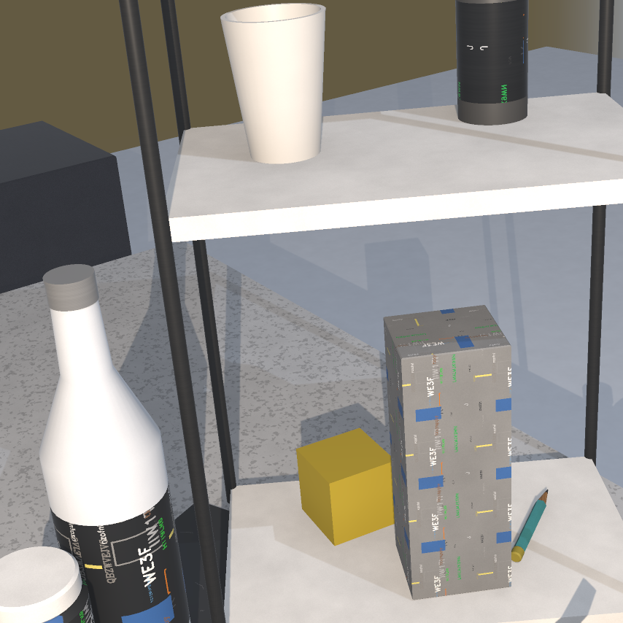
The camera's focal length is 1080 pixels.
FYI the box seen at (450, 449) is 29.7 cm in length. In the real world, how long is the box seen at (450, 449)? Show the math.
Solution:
Real size ~ 29.7 cm (as stated)
So the length is 29.7 cm.
